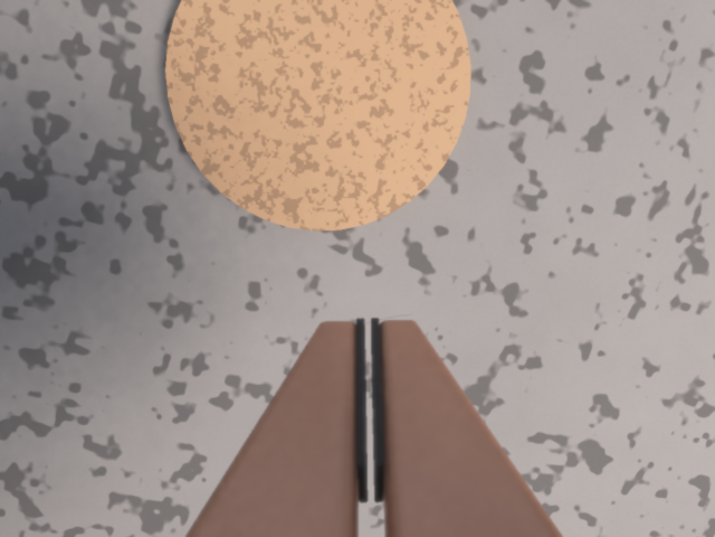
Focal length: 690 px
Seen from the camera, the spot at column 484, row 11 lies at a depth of 20 cm.
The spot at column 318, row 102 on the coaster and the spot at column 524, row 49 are 6 cm apart.
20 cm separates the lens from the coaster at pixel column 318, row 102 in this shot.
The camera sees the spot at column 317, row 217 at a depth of 21 cm.
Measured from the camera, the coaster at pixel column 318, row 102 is 20 cm away.
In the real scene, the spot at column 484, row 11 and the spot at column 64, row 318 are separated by 16 cm, point to point.
